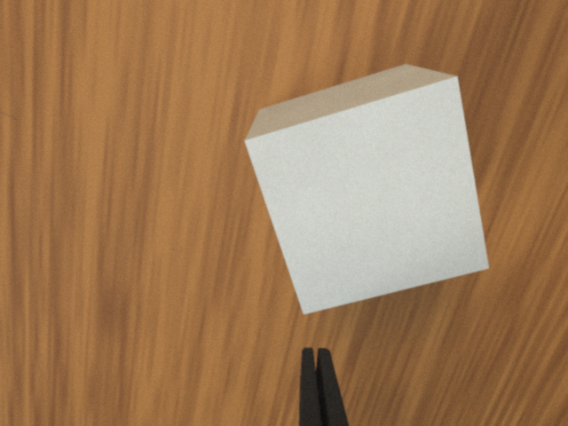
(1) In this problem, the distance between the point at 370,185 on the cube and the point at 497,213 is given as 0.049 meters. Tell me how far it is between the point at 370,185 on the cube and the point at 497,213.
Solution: 0.049 meters
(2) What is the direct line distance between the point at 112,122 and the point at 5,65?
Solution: 0.023 meters
